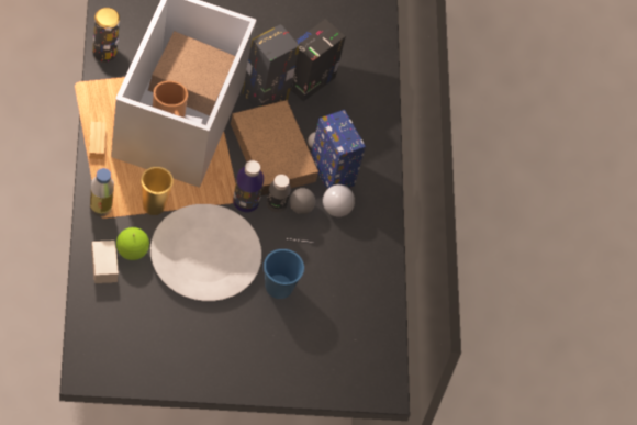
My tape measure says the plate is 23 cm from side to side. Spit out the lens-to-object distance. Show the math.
Real size ≈ 23.0 cm (from the question)
Endpoints: (151, 252), (260, 252)
Apparent size = 260 - 151 = 109 px
Focal length ≈ 2050 px
Depth = focal length · real size / apparent size = 2050 · 23.0 / 109 = 432.6 cm
